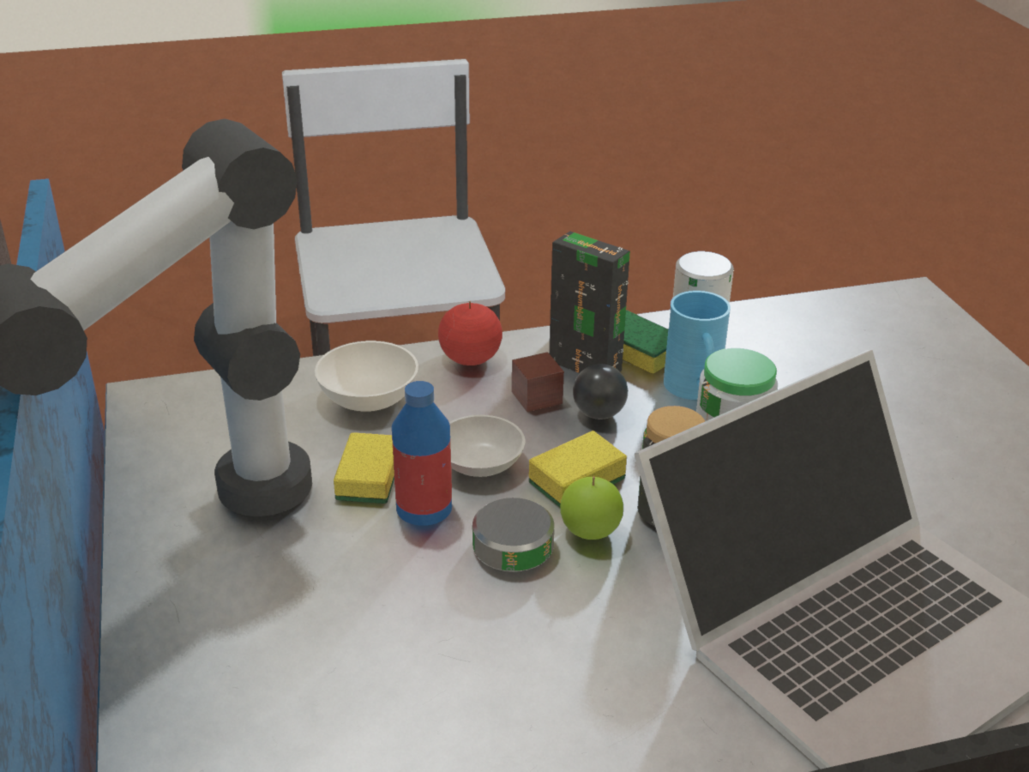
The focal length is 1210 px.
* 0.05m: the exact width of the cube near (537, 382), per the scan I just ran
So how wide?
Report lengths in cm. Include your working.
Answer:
Actual size = 5.0 cm (from the question)
No estimate is needed, so the answer is 5.0 cm.
